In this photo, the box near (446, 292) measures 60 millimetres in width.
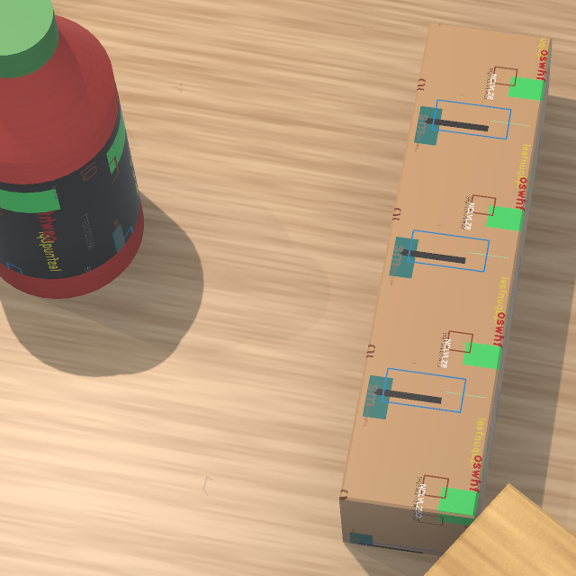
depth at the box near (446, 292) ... 1099 millimetres
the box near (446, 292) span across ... 60 millimetres
